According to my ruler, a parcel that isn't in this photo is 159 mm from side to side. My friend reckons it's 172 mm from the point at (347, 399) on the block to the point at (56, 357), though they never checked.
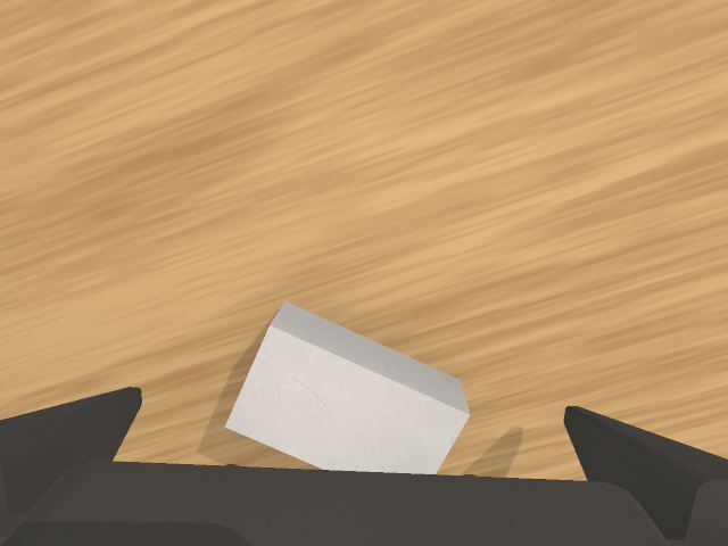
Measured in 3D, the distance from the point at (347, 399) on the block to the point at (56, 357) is 88 mm.
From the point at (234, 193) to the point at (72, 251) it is 48 mm.
